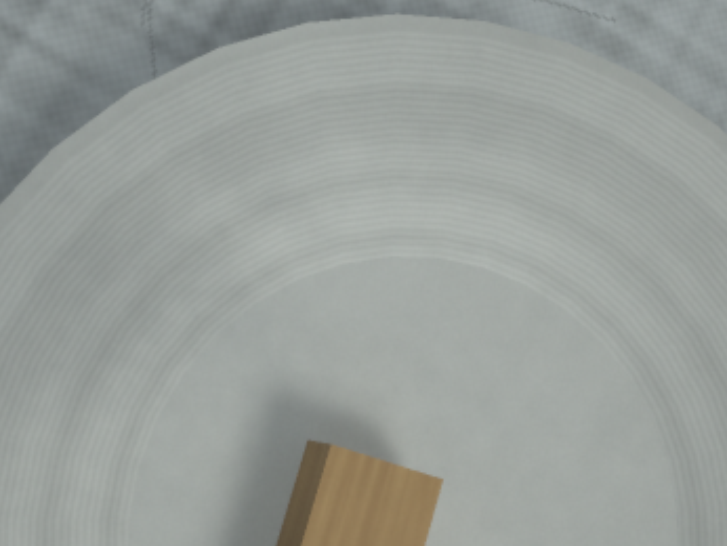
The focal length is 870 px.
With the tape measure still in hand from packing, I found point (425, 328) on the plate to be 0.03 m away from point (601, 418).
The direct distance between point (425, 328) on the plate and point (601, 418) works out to 0.03 m.
